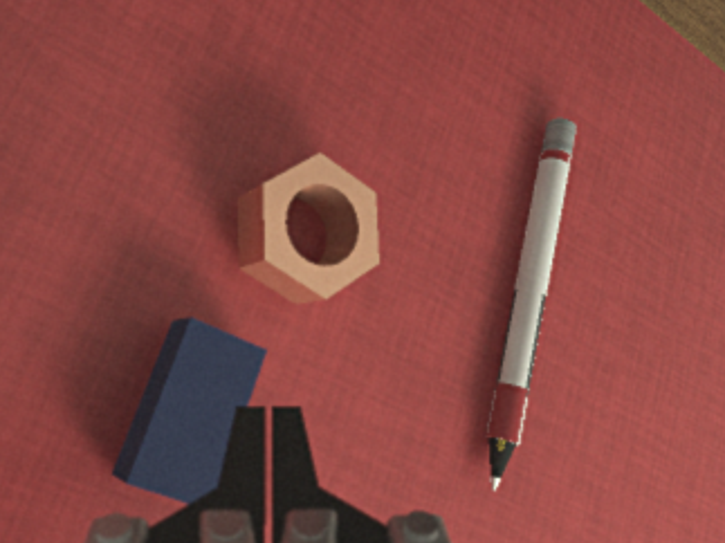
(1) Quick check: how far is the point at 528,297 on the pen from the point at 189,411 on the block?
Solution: 4.4 inches.
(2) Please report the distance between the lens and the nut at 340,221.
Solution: 7.6 inches.
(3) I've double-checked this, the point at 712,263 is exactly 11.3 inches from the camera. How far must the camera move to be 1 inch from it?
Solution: 10.3 inches.
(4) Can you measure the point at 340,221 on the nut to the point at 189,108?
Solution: 1.9 inches.
